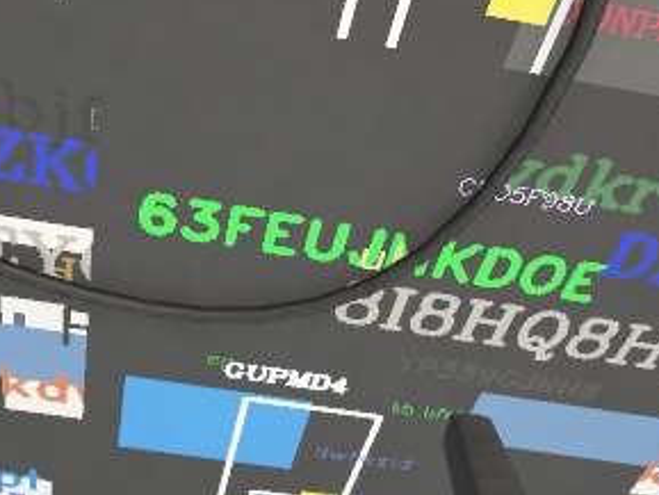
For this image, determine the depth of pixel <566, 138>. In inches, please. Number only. 7.3
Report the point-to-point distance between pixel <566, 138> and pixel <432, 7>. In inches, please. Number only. 1.8
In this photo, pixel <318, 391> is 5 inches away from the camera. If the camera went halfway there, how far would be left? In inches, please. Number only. 2.5
